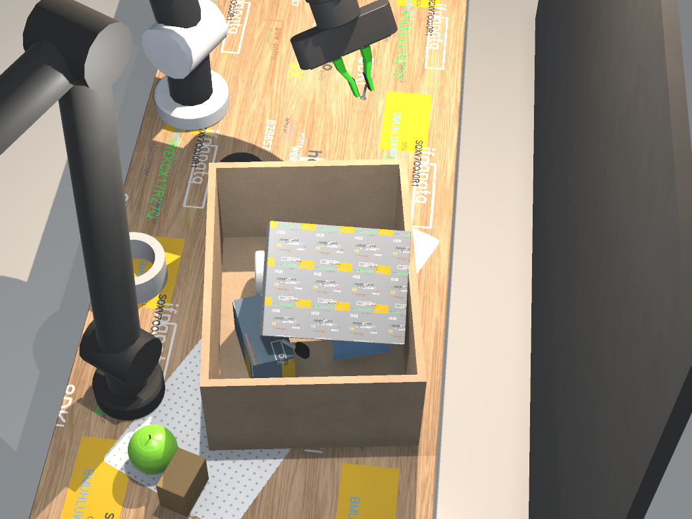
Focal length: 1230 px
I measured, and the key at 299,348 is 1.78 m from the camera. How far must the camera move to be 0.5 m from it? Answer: 1.28 m
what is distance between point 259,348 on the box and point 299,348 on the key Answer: 0.06 m
